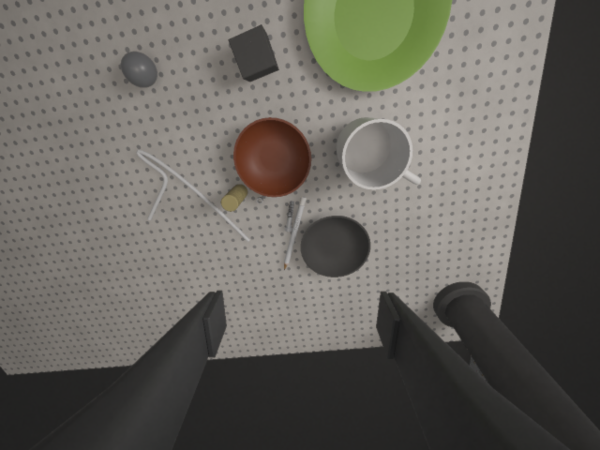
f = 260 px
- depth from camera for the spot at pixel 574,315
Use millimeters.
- 1463 mm
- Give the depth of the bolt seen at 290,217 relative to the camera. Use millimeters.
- 415 mm
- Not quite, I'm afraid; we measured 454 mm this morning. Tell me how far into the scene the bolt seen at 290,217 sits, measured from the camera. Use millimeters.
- 454 mm
